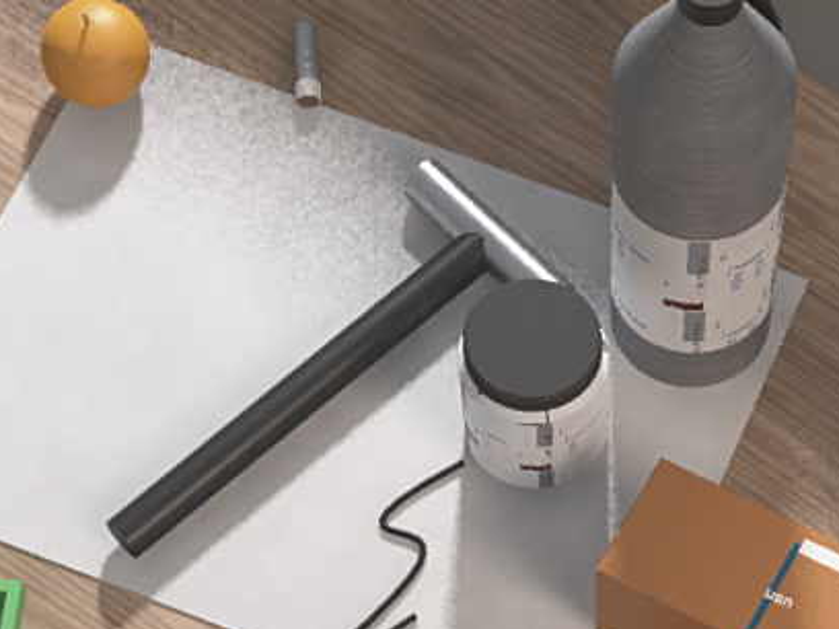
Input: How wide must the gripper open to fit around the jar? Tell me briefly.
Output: Close to 0.07 m.
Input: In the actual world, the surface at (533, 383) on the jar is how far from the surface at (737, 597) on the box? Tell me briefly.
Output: Close to 0.15 m.
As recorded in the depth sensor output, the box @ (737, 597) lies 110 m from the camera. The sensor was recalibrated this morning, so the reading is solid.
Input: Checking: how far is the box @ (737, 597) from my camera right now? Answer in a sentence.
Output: 110 m can't be right. It looks like about 1.42 m.
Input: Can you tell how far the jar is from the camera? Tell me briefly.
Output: Close to 1.44 m.
